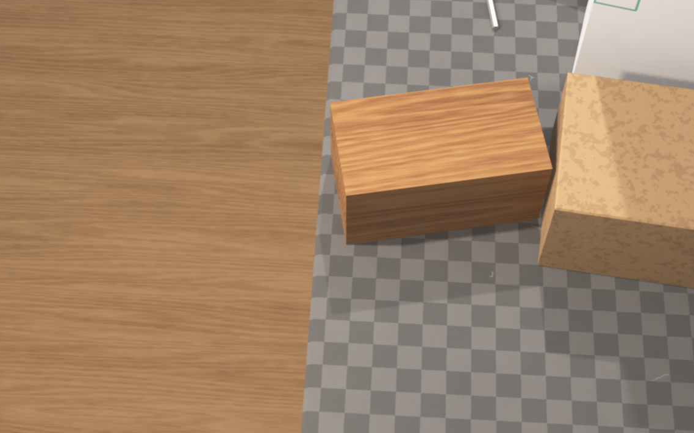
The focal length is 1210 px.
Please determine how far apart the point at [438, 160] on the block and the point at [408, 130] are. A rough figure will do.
2 centimetres
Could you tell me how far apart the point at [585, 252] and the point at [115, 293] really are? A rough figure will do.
111 centimetres
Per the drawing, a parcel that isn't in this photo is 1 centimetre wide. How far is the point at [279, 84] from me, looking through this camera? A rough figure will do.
175 centimetres
